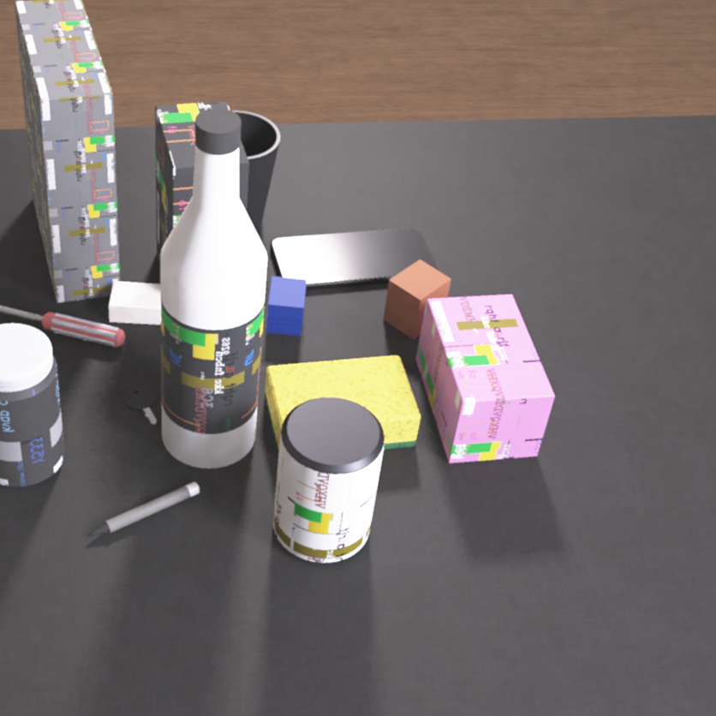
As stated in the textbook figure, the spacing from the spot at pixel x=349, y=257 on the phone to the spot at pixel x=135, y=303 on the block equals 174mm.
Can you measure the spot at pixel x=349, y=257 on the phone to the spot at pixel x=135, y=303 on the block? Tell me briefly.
174mm

